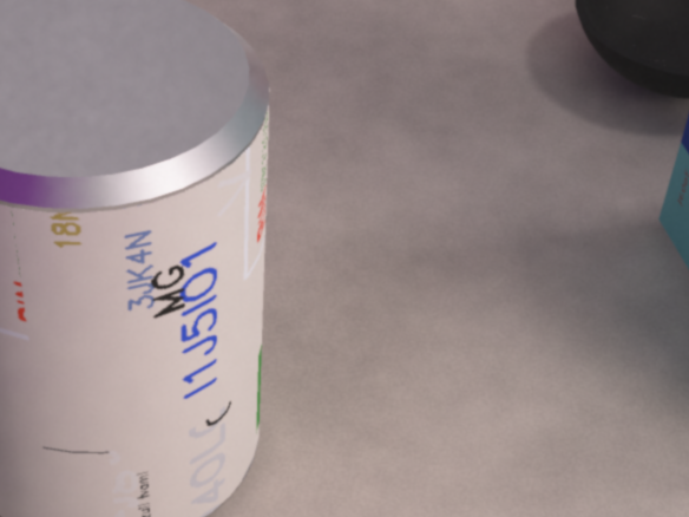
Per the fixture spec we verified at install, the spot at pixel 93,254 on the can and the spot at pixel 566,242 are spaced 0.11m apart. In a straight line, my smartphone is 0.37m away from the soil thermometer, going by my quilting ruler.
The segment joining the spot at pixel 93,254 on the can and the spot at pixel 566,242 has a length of 0.11m.
